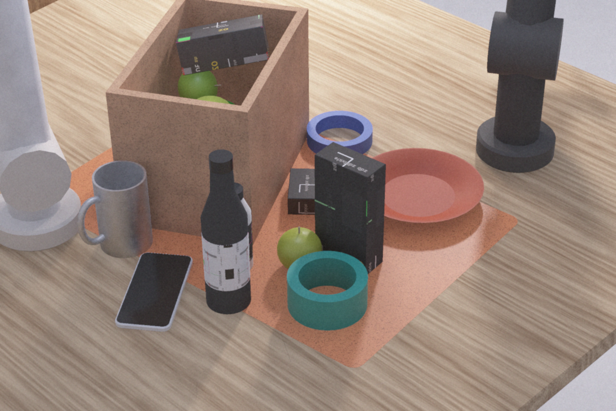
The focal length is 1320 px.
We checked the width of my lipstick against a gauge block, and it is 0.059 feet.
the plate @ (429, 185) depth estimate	6.5 feet
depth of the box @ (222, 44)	6.2 feet
